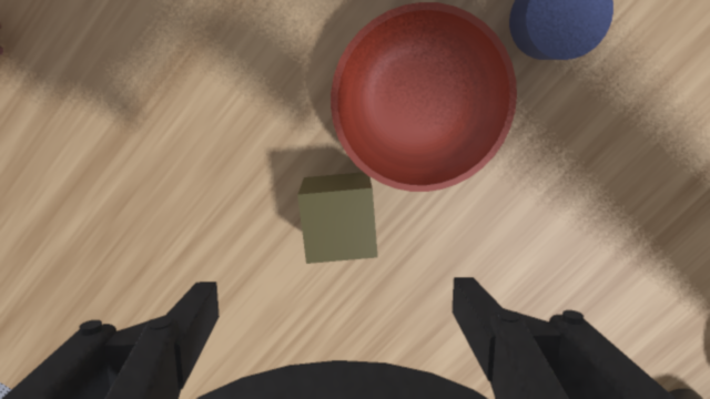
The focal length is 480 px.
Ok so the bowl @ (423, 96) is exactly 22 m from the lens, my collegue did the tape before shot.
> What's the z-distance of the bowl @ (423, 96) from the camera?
22 m can't be right. It looks like about 22.1 cm.
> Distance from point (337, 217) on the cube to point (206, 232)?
roughly 7.6 cm
